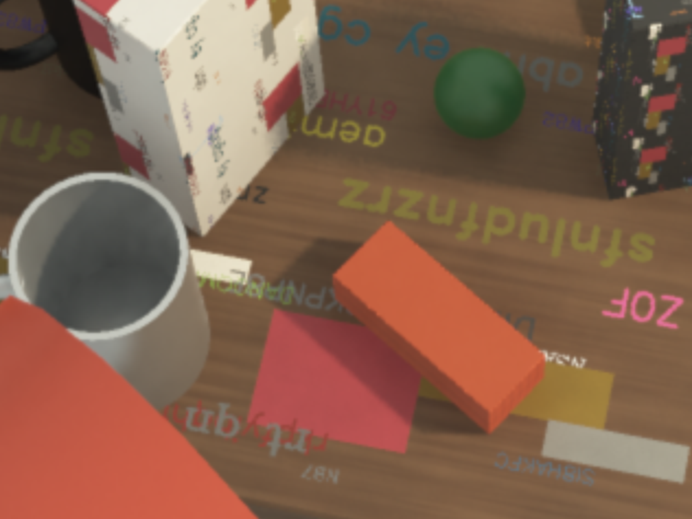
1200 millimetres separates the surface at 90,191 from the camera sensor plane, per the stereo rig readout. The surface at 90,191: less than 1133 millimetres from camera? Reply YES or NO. NO
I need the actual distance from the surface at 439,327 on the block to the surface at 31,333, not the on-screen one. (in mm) around 599 millimetres
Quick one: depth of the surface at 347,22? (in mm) around 1335 millimetres
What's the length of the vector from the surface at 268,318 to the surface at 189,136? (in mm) around 124 millimetres
